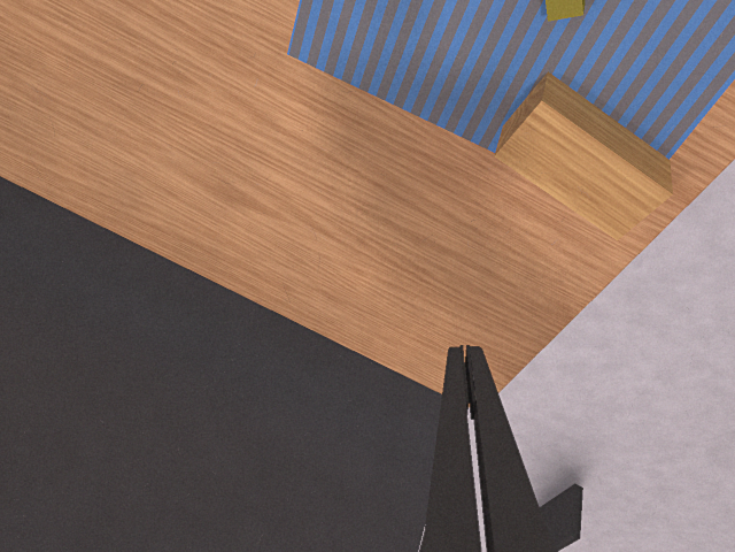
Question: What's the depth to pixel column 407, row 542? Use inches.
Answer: 26.2 inches

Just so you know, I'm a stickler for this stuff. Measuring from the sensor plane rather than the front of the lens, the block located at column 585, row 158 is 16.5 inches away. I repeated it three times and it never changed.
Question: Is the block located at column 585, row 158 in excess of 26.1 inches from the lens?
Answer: no

